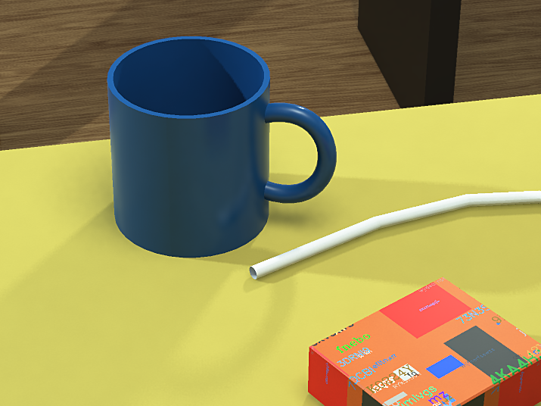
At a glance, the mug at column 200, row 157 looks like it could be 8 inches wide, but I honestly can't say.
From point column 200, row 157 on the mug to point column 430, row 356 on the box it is 6 inches.
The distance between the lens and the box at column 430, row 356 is 28 inches.
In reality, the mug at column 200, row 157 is 4 inches wide.
